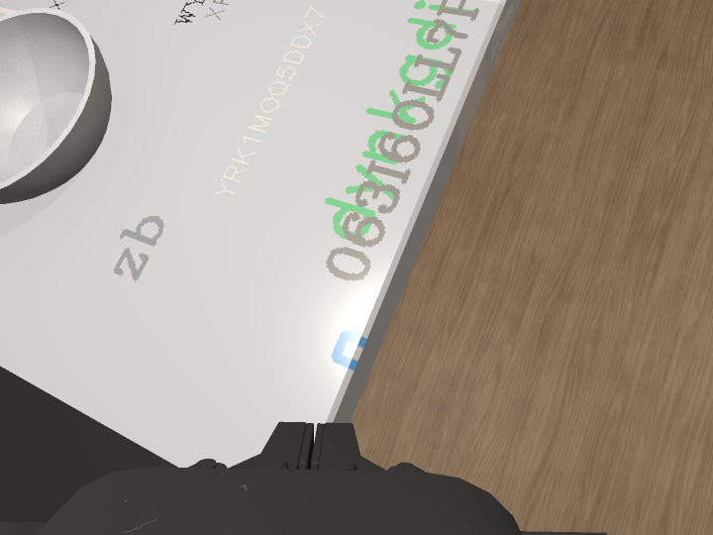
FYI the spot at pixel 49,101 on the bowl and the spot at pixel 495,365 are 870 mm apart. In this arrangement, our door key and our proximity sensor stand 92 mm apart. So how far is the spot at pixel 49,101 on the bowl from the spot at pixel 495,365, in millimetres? 870 mm.
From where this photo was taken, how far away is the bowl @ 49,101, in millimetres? 261 mm.
